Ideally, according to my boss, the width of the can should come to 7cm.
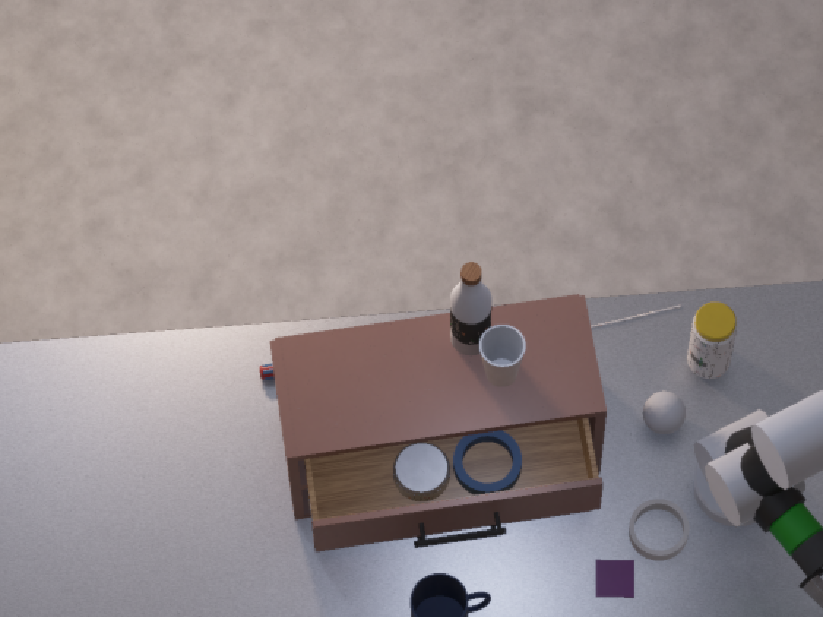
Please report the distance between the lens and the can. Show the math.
Real size ≈ 8.3 cm
Opposite edges: (393, 471), (449, 471)
Size in pixels = 449 − 393 = 56 px
Focal length ≈ 3220 px
Distance = focal length × real size / size in pixels = 3220 × 8.3 / 56 = 477.3 cm
